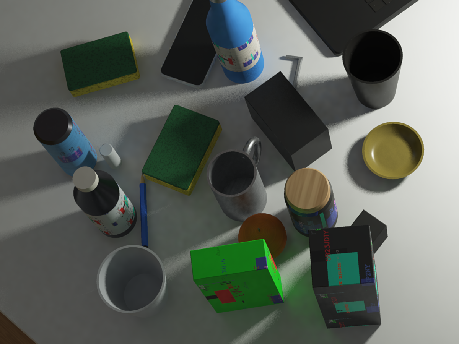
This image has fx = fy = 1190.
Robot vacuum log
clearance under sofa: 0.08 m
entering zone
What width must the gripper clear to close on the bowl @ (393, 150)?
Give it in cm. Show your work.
Distance from the camera: about 159.9 cm
Edge pixels: (362, 150), (424, 150)
Size in the image = 424 - 362 = 62 px
Actual size = distance from the camera * size in the image / focal length = 159.9 * 62 / 1190 = 8.3 cm
